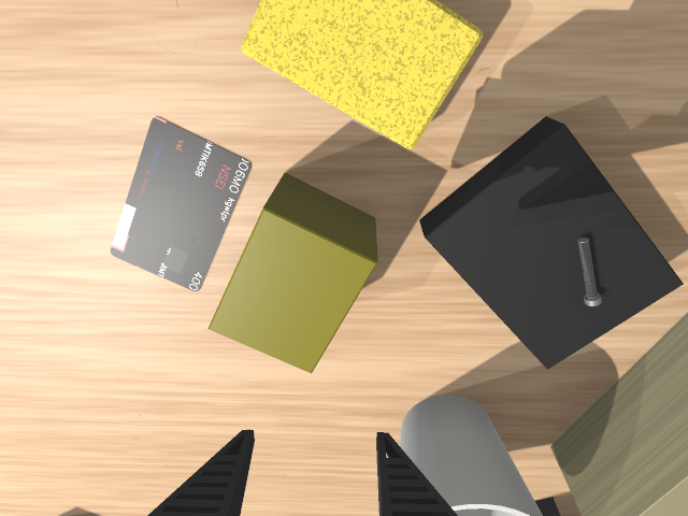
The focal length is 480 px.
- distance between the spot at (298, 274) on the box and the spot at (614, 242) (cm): 15.2
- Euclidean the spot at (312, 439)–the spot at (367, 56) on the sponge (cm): 24.4
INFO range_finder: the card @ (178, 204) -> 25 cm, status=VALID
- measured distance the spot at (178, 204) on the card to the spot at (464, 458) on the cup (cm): 19.4
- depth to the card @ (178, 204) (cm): 25
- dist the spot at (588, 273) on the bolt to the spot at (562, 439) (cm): 13.3
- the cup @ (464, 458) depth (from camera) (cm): 24
